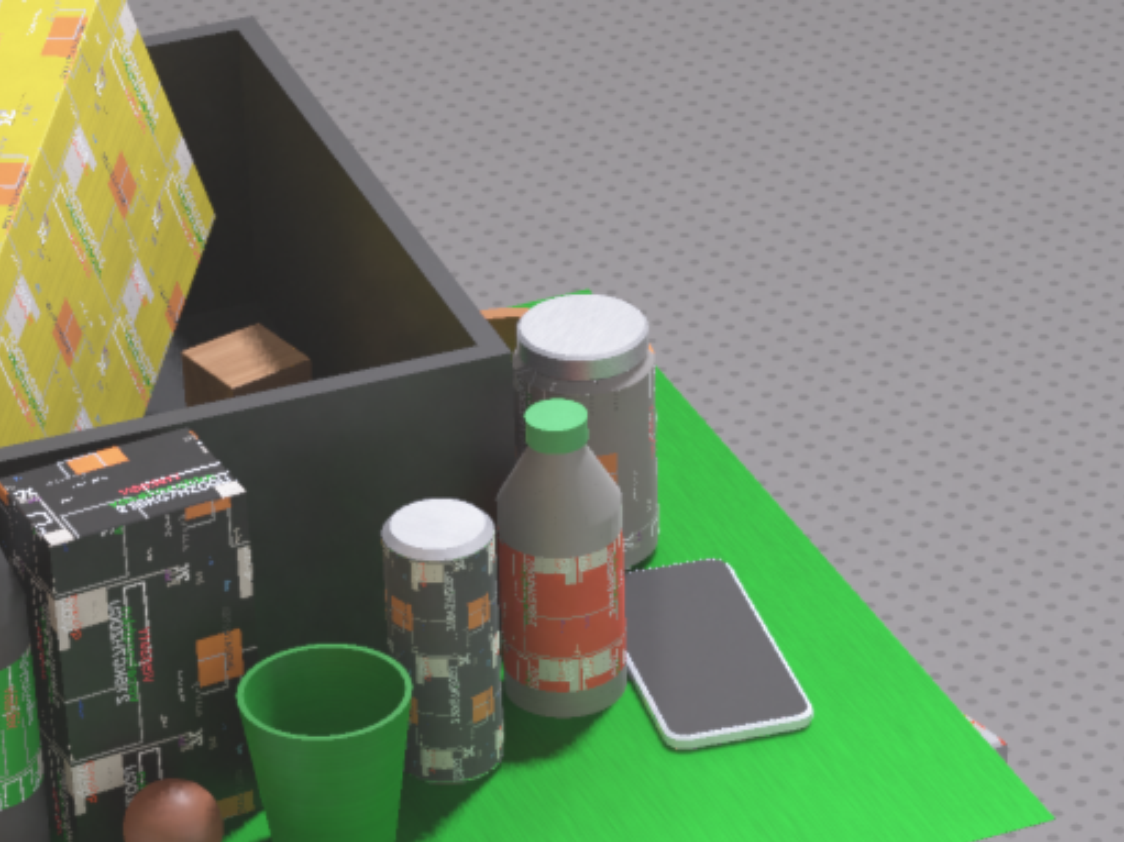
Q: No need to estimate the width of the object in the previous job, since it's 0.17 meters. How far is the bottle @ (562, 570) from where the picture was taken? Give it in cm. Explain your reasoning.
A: Real size ≈ 6.0 cm
Edge pixels: (501, 560), (624, 556)
Size in pixels = √((624 - 501)² + (560 - 556)²) = 123 px
Focal length ≈ 5280 px
Depth = focal length · real size / size in pixels = 5280 · 6.0 / 123 = 257.6 cm
